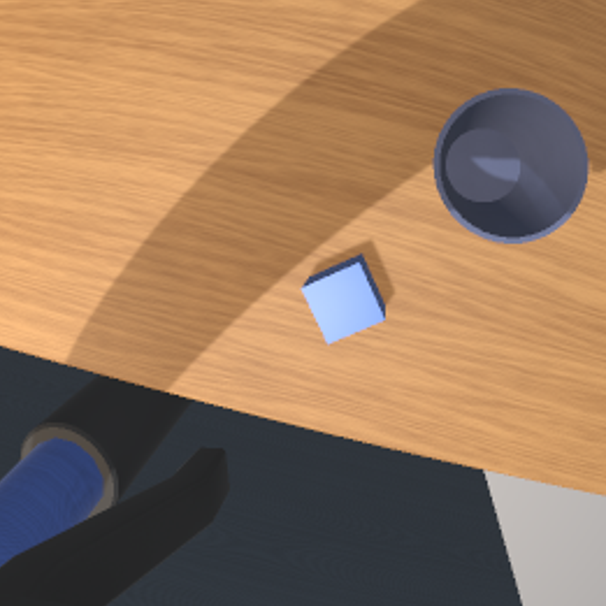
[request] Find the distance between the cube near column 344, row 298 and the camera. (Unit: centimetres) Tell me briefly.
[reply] Looks like 36.7 centimetres.
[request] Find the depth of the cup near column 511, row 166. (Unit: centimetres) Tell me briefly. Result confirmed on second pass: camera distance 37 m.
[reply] That 37 m doesn't fit this picture. I'd estimate 36.8 centimetres.
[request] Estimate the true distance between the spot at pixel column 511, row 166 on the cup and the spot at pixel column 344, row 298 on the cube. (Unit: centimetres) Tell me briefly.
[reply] Approximately 13.6 centimetres.
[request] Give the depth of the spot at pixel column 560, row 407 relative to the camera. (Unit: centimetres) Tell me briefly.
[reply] Depth: 40.2 centimetres.
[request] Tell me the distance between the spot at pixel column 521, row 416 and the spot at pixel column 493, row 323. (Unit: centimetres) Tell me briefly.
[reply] Estimated: 7.2 centimetres.
